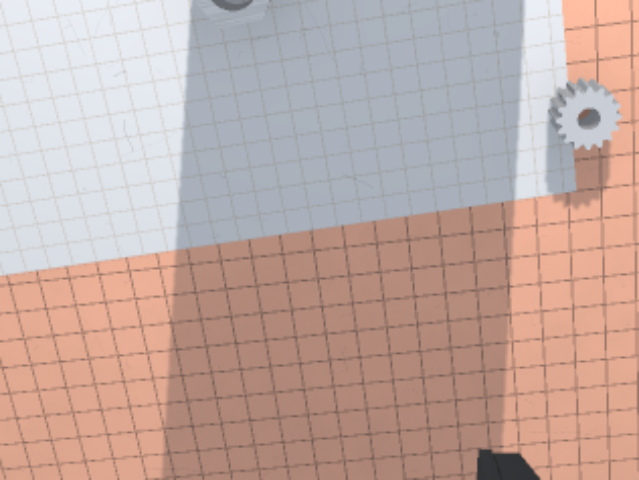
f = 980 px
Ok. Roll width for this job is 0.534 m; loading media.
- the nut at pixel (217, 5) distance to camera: 0.389 m
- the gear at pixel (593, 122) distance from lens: 0.41 m
